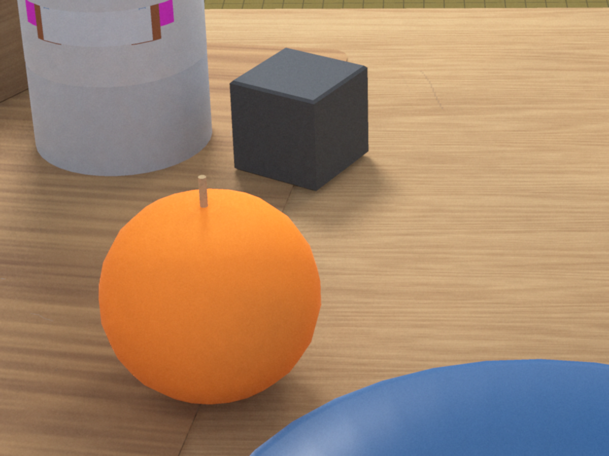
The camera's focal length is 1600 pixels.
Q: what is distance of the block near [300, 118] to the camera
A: about 62.8 cm
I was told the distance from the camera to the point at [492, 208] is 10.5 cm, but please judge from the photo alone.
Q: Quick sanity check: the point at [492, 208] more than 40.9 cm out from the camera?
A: yes
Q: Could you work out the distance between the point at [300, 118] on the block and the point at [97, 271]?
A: about 10.2 cm
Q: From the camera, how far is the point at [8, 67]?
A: about 72.1 cm
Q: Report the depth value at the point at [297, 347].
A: about 49.9 cm
